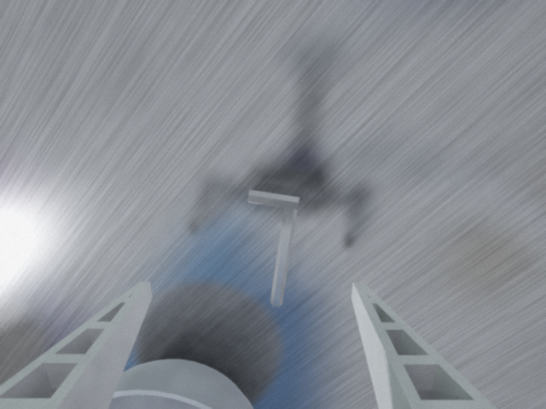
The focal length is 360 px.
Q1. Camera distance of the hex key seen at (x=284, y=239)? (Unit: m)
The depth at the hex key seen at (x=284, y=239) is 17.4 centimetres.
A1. 0.174 metres, going by the figure you gave.

